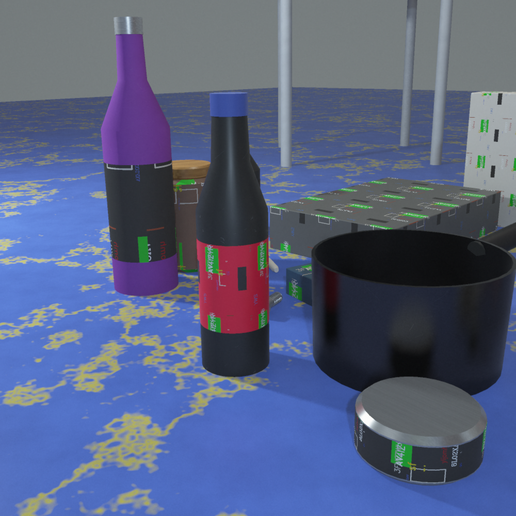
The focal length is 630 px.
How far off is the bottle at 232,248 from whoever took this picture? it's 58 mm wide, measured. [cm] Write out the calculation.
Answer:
Actual span ≈ 5.8 cm (as stated)
Endpoints: (197, 235), (268, 234)
Apparent span = √((268 - 197)² + (235 - 234)²) = 71 px
Distance from the camera = focal length · actual span / apparent span = 630 · 5.8 / 71 = 51.5 cm
